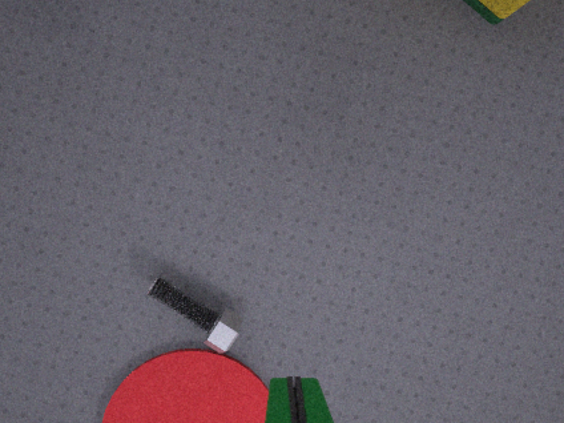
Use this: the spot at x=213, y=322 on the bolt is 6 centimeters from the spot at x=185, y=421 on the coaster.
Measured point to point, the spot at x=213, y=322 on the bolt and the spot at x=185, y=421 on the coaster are 6 centimeters apart.
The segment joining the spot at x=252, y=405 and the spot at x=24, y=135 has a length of 19 centimeters.
